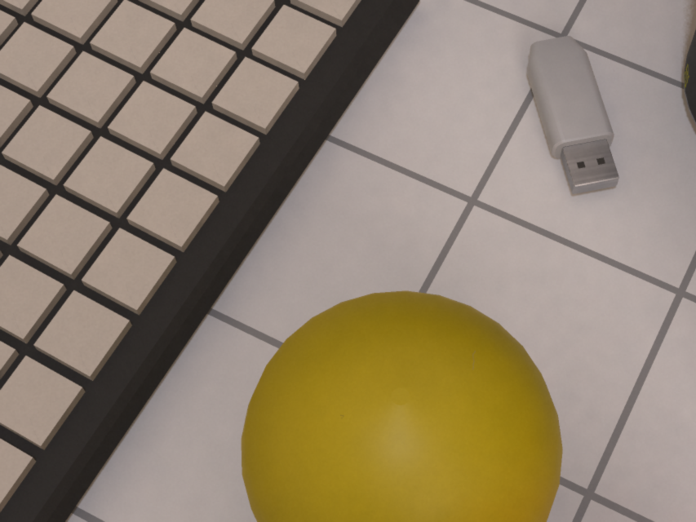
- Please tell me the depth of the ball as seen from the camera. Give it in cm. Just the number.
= 23.4
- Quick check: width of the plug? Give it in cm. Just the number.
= 1.7
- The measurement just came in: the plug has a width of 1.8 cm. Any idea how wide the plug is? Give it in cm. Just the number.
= 1.8
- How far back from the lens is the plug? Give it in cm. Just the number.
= 35.8
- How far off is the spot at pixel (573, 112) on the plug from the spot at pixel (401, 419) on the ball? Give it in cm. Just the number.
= 13.6
